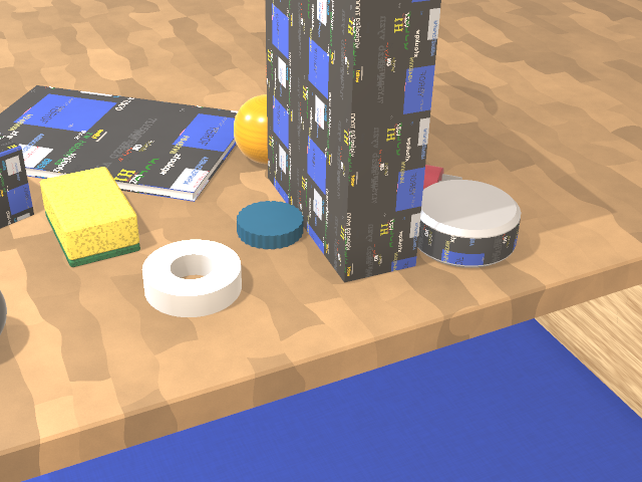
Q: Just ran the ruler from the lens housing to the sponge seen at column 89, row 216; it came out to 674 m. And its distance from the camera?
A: About 674 mm, going by the photo. Is 674 m a typo?
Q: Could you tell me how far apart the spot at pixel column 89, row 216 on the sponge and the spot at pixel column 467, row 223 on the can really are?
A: About 289 mm.
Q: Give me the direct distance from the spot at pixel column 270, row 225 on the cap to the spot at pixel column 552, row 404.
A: About 1044 mm.
